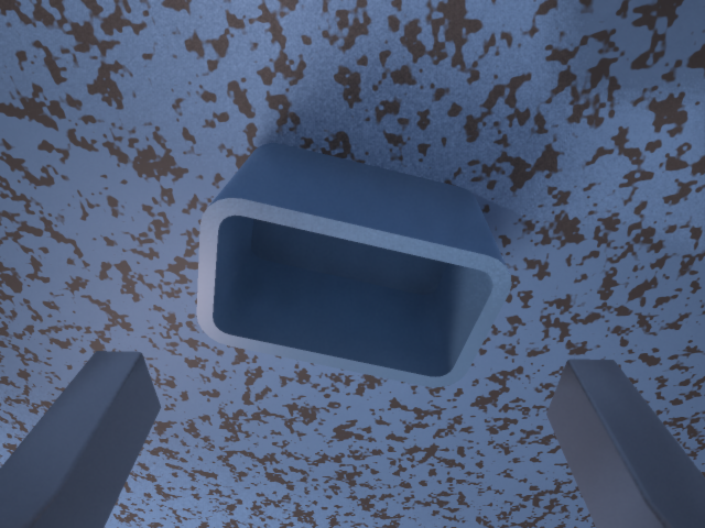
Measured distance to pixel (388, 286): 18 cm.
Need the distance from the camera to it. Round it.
18 cm
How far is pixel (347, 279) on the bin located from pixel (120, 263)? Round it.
Approximately 10 cm
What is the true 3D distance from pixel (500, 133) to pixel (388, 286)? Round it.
Approximately 7 cm
